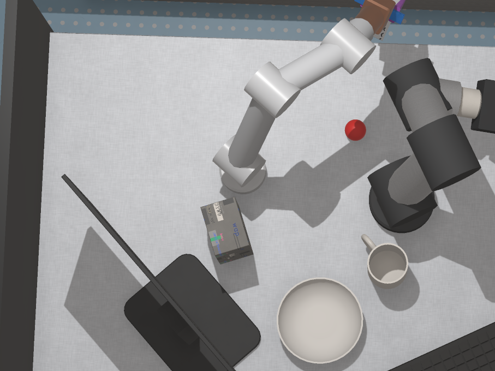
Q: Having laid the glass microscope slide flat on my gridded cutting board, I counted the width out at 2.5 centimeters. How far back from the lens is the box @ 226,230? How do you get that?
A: Actual size ≈ 6.5 cm
Edges: (209, 236), (244, 225)
Size in pixels = √((244 - 209)² + (236 - 225)²) = 37 px
Focal length ≈ 2370 px
Depth = focal length × actual size / size in pixels = 2370 × 6.5 / 37 = 416.4 cm
